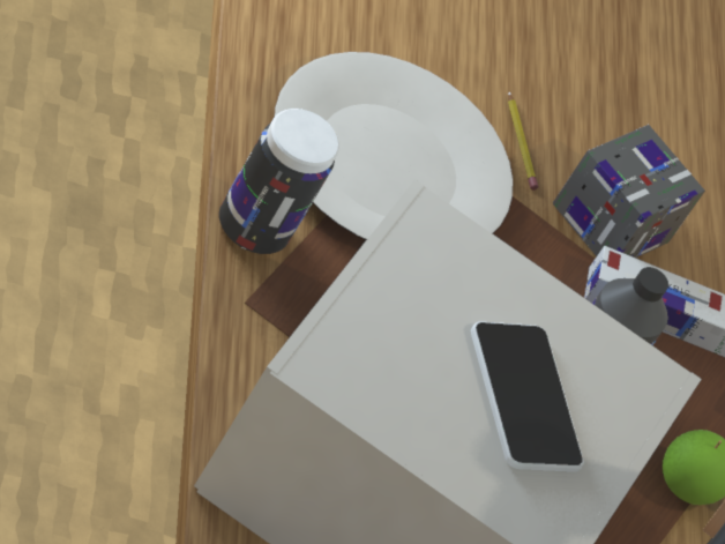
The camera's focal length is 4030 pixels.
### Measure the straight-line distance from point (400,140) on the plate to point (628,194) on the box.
Approximately 23 cm.

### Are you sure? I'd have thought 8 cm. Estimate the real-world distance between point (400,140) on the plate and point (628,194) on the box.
Approximately 23 cm.

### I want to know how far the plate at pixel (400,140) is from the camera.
Approximately 383 cm.

